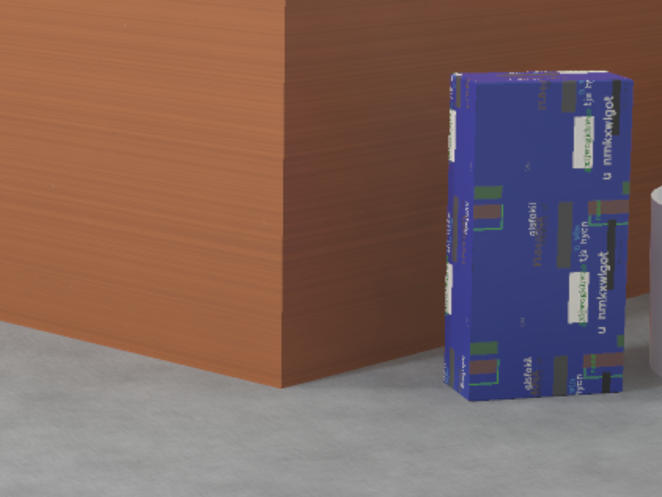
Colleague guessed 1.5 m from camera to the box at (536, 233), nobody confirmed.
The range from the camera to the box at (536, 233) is 1.2 m.
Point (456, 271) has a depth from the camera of 1.2 m.
